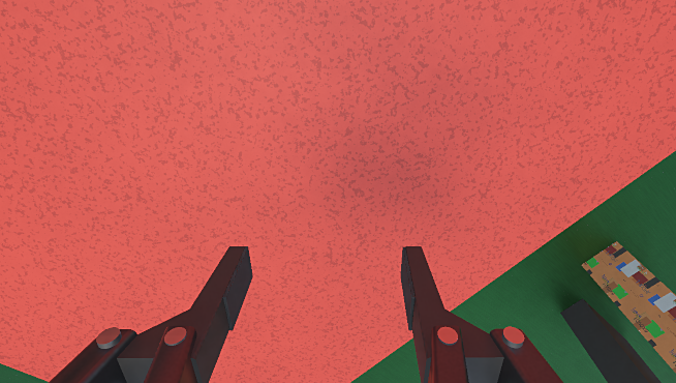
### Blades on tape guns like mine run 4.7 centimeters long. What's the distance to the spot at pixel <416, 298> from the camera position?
9.6 centimeters.

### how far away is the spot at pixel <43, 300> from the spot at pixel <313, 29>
28.3 centimeters.

